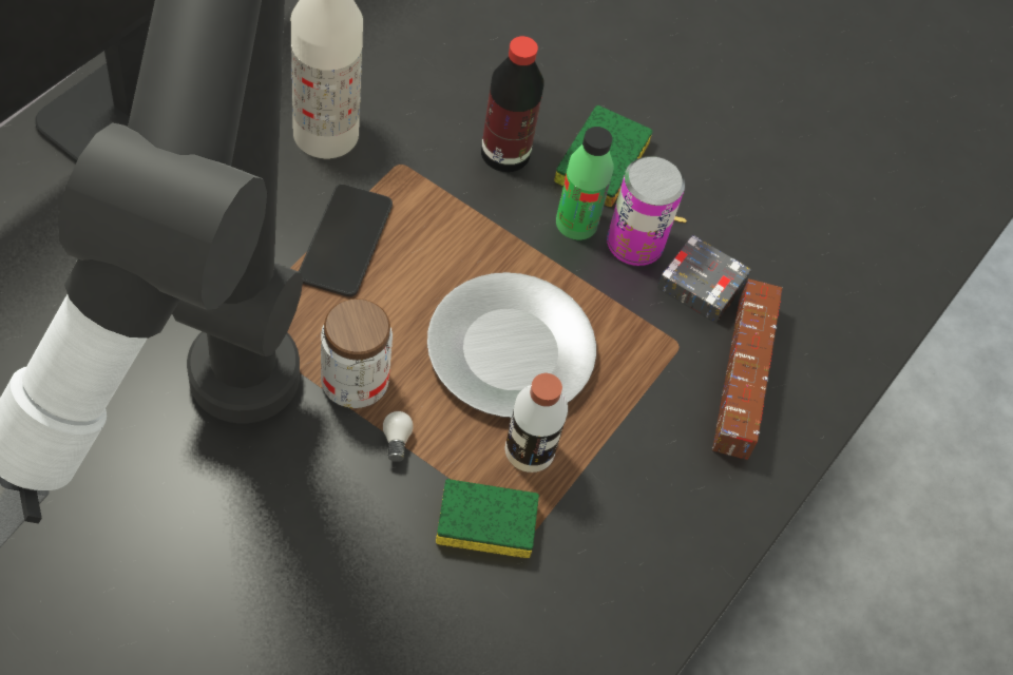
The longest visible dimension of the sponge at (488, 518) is 0.3 ft.
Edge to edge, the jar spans 0.2 ft.
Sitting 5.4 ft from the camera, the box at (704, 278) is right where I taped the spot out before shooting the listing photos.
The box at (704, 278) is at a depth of 5.4 ft.
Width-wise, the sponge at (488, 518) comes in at 0.2 ft.
